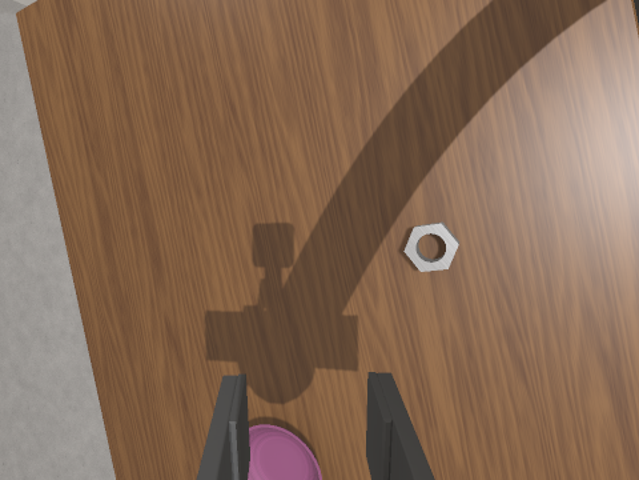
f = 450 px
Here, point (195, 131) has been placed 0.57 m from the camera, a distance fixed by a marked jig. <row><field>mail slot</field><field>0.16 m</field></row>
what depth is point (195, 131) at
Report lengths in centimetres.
57 centimetres

